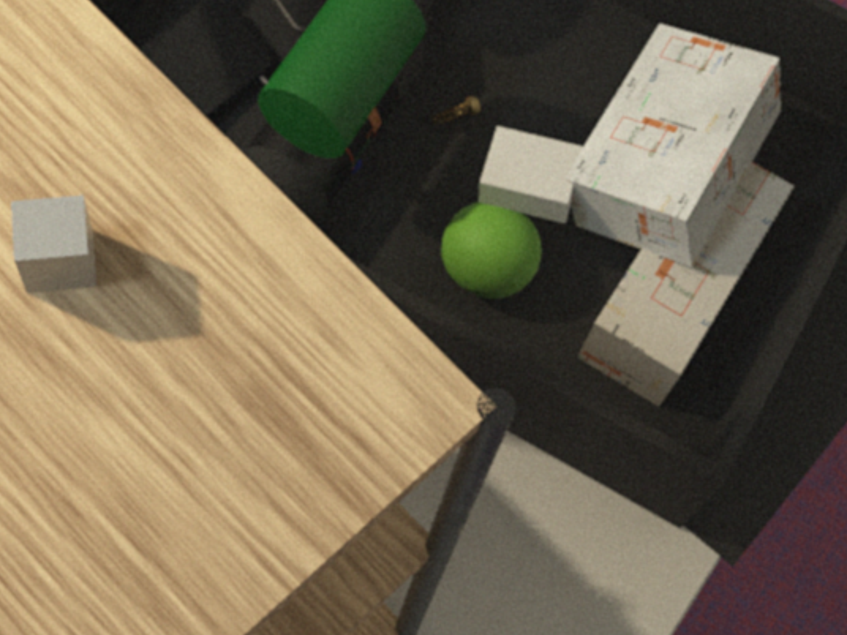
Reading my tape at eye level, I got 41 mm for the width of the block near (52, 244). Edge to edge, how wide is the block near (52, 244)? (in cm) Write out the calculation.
Physical span = 4.1 cm (as stated)
Answer: 4.1 cm
